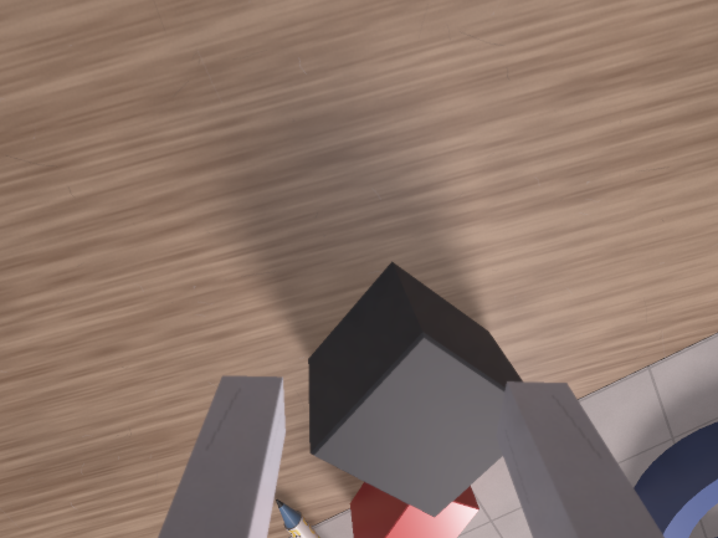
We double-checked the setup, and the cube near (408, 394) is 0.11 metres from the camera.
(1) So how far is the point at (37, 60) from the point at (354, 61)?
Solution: I get 0.075 metres.
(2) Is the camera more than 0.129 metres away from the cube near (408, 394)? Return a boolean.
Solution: false
